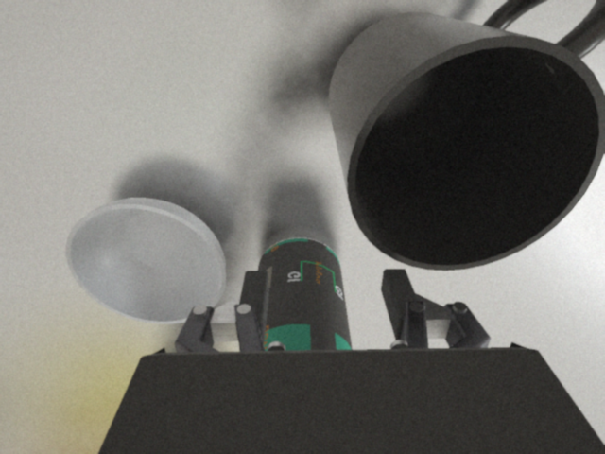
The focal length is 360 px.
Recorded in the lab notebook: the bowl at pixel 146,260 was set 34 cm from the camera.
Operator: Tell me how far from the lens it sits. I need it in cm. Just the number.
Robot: 34
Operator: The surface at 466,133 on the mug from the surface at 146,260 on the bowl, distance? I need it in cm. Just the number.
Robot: 29.3
